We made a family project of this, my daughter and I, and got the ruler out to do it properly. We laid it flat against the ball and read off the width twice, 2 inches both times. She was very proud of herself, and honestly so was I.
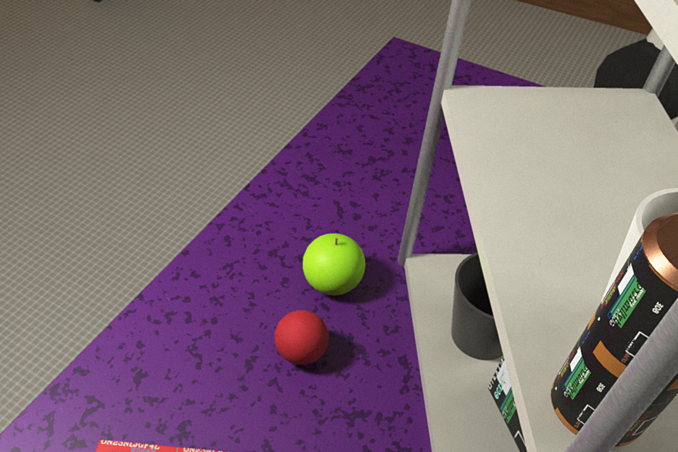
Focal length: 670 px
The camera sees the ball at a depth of 24 inches.
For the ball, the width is 2 inches.
